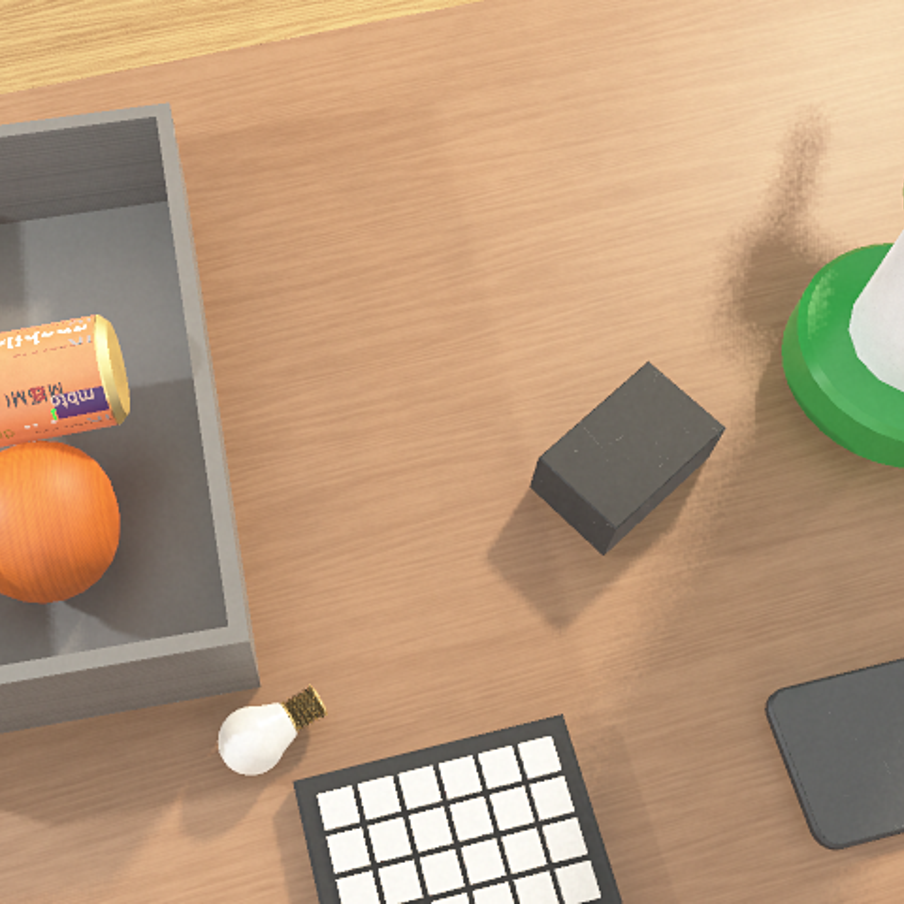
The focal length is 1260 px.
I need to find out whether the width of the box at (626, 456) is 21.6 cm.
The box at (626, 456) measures 5.5 cm across.
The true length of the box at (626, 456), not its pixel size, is 8.8 cm.
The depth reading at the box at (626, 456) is 62.5 cm.
